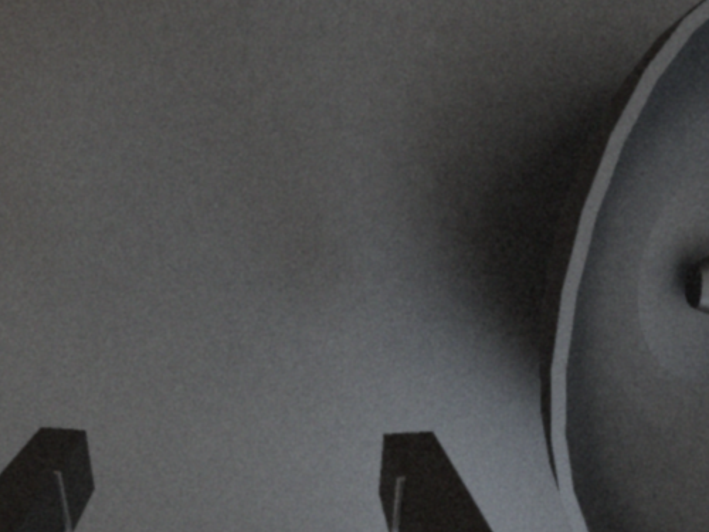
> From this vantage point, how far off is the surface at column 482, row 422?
168 mm
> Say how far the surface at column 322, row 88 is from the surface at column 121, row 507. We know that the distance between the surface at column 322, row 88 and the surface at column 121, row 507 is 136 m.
136 m can't be right. It looks like about 136 mm.
